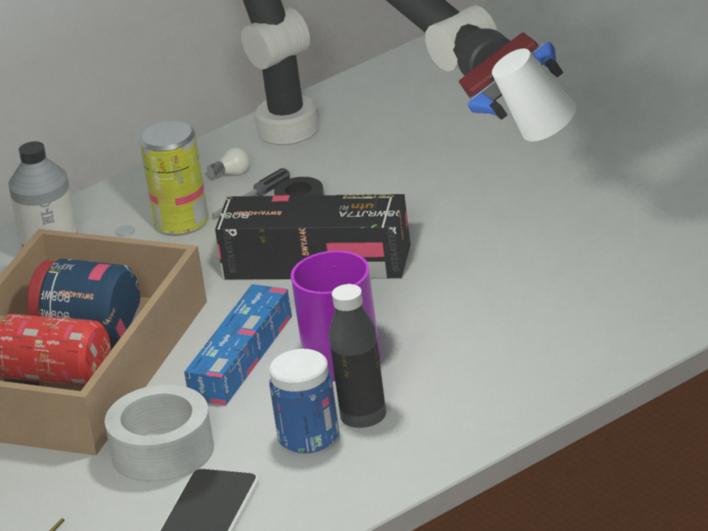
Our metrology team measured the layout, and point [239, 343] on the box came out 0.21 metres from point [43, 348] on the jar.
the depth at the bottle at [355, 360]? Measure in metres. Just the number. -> 3.04
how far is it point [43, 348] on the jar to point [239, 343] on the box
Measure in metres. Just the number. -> 0.21
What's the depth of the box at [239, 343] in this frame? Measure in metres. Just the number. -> 3.18
